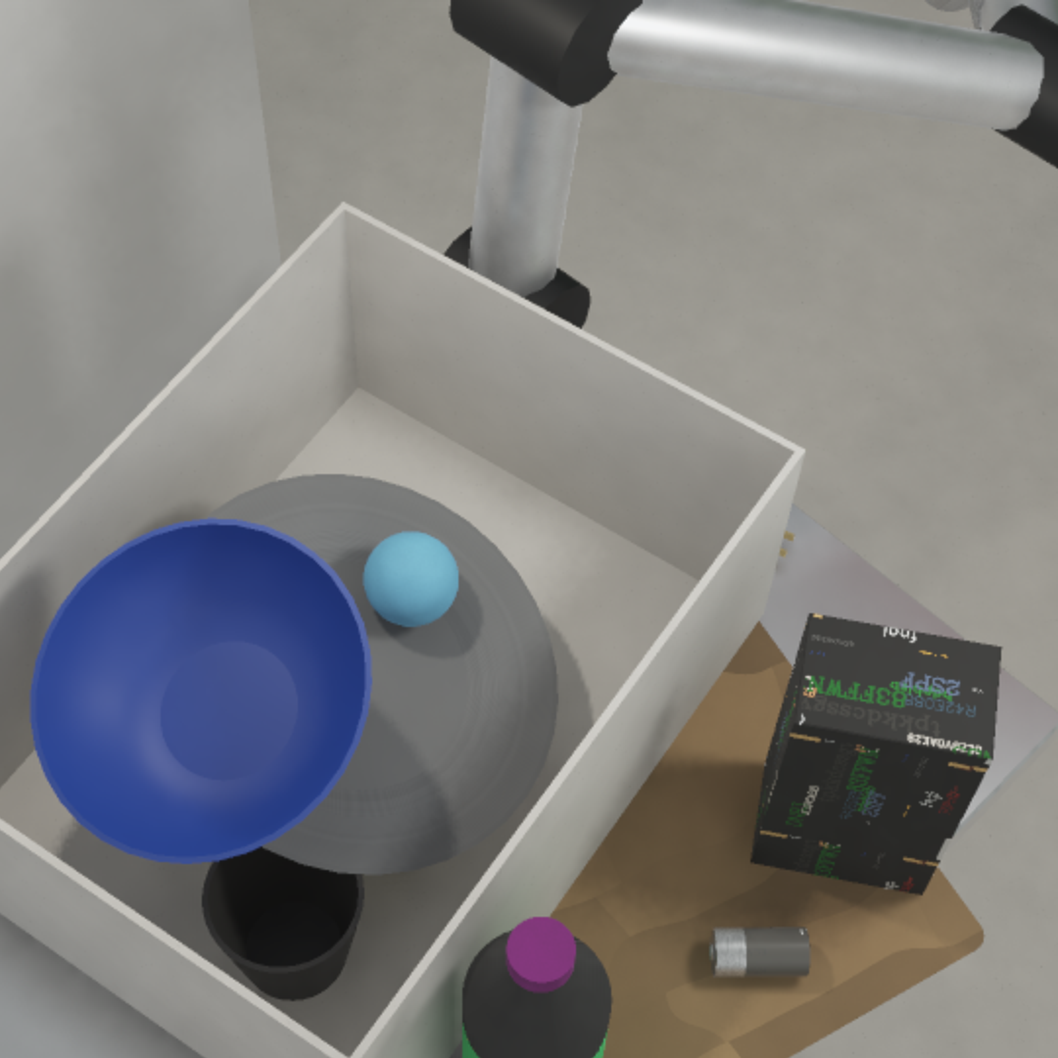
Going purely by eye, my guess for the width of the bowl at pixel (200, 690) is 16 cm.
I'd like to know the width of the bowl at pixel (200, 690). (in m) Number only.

0.166

